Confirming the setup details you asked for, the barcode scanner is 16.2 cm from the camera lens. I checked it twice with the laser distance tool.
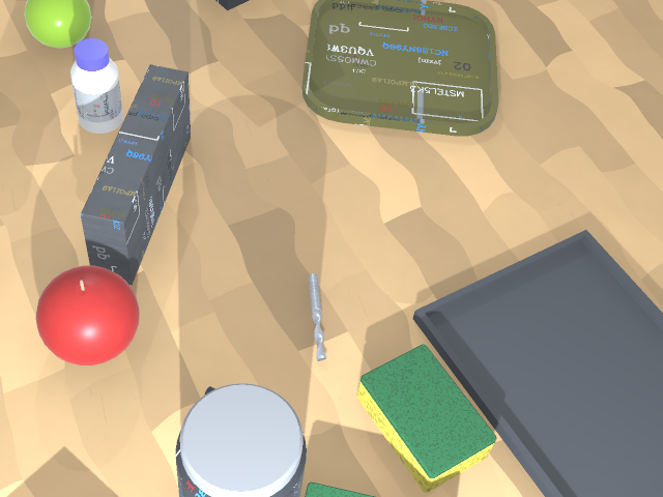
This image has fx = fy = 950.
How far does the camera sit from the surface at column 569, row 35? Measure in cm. 107.2
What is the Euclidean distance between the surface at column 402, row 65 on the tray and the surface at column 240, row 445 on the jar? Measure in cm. 54.5
